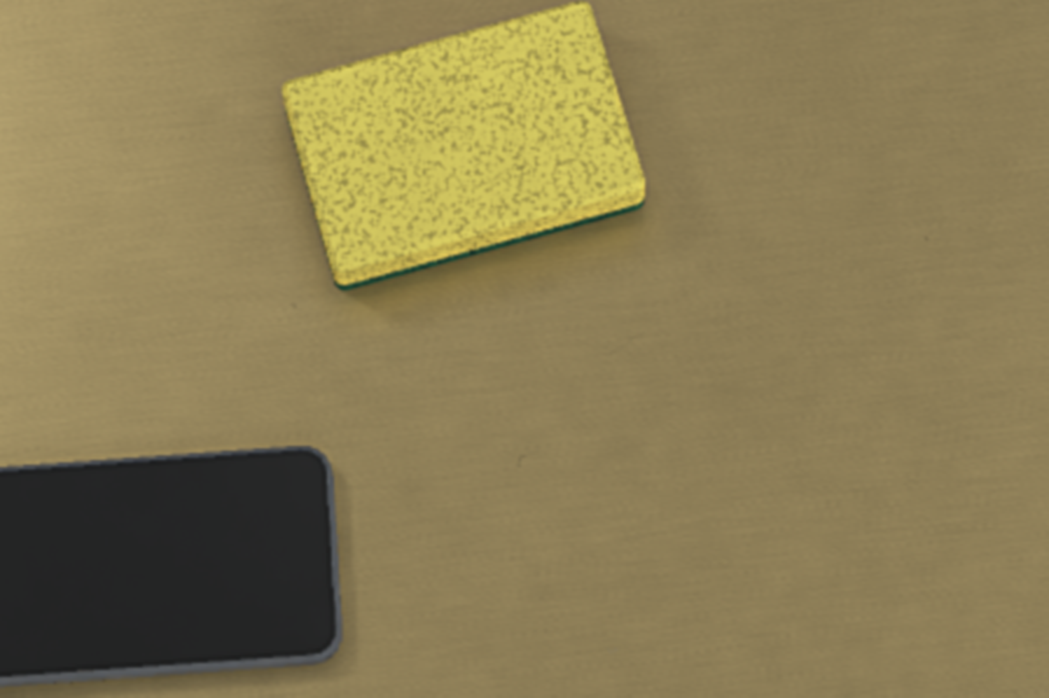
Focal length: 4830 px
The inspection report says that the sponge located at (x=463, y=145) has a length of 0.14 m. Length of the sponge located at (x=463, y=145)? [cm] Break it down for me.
Physical size = 14.0 cm (given)
There's nothing to calculate: the length is 14.0 cm.
